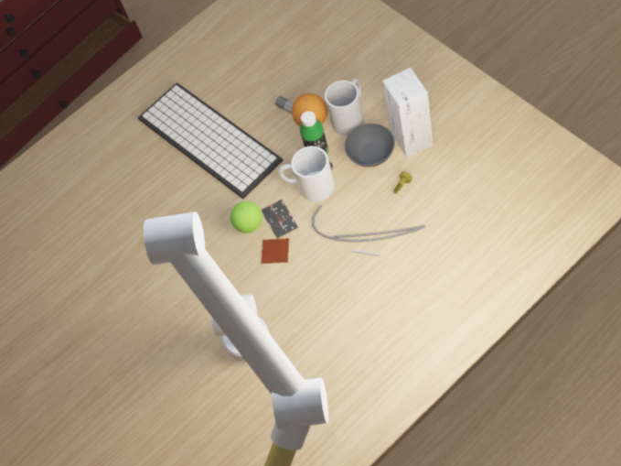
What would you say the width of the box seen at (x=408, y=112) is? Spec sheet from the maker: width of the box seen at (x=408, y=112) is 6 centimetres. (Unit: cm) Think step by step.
Actual size = 6.0 cm, as given
There's nothing to calculate: the width is 6.0 cm.
